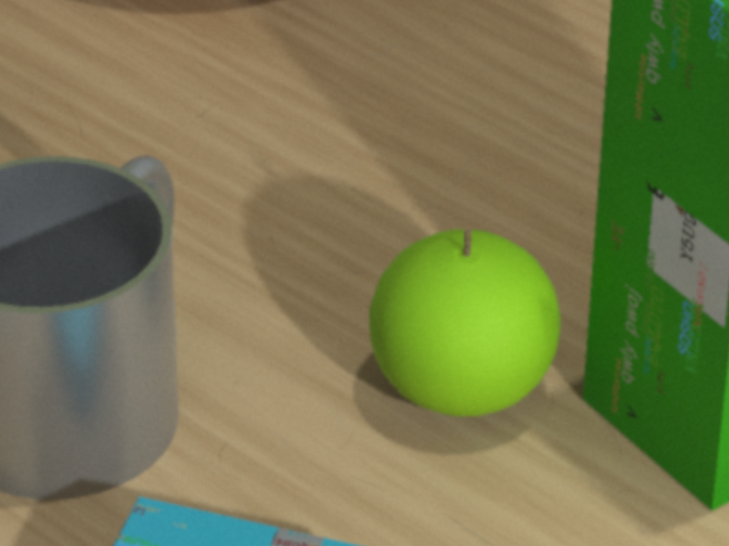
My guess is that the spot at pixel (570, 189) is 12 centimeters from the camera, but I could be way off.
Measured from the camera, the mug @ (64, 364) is 97.9 centimeters away.
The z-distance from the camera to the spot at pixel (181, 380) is 106.3 centimeters.
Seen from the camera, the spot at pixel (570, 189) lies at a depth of 115 centimeters.
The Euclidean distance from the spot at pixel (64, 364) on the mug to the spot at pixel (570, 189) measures 25.3 centimeters.
